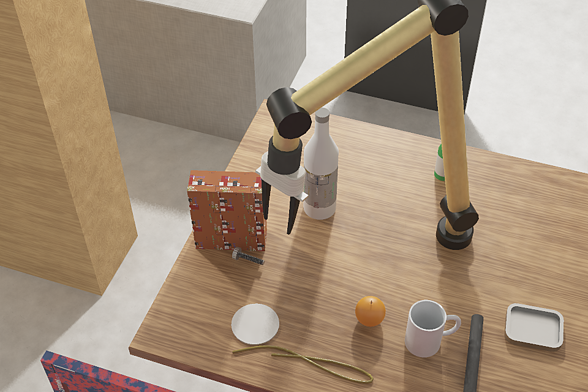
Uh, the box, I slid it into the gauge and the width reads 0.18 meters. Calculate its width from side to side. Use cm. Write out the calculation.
Actual size = 18.0 cm (your figure)
No estimate is needed, so the answer is 18.0 cm.
